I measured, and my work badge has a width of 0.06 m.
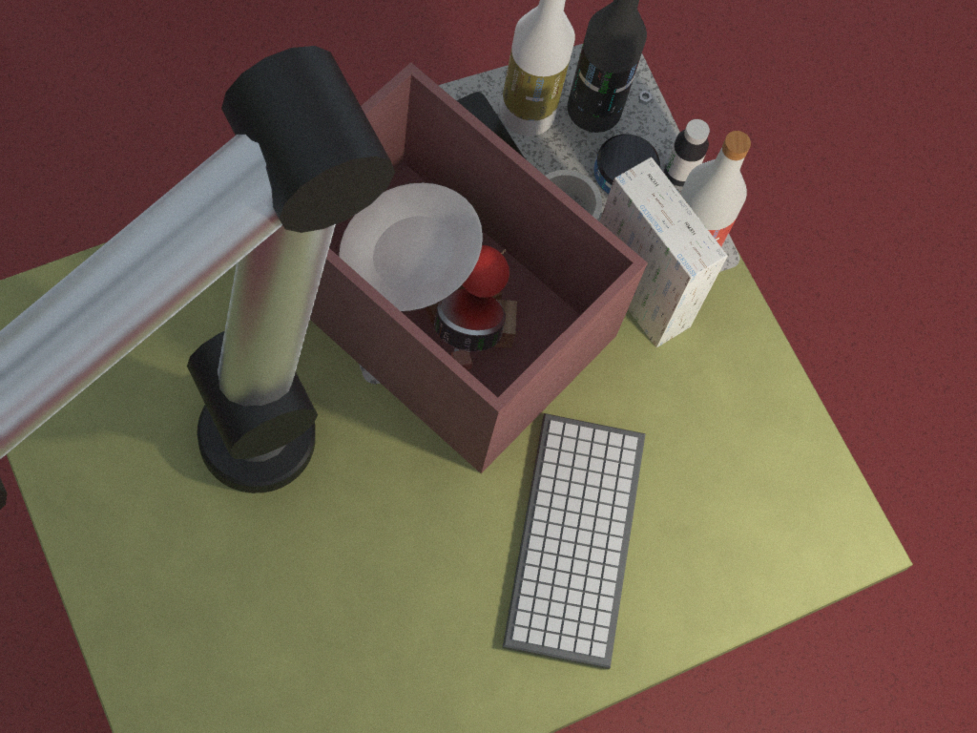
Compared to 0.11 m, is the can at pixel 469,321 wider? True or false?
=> False.
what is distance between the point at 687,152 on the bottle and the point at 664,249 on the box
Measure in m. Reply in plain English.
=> Roughly 0.24 m in a straight line.
